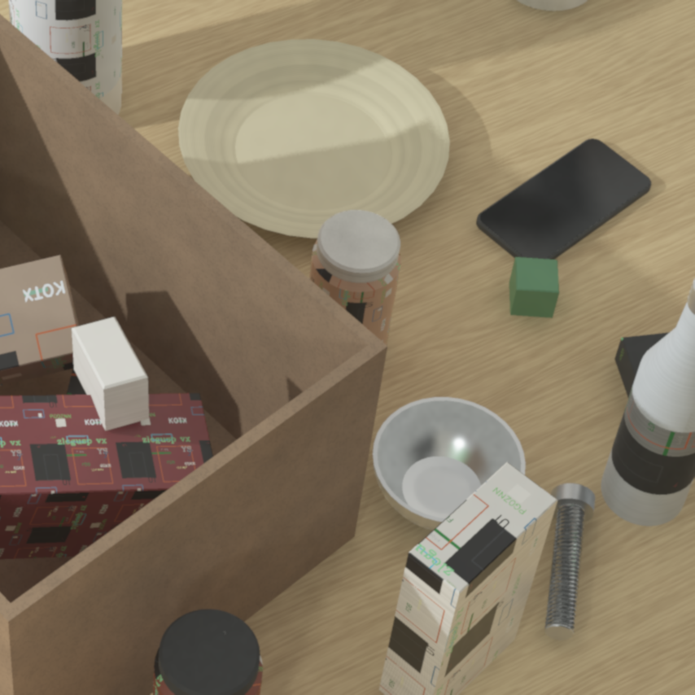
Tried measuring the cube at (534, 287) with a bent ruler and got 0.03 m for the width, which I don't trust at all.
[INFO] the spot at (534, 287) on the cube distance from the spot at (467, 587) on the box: 0.38 m
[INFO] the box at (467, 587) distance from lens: 1.26 m
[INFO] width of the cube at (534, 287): 0.04 m
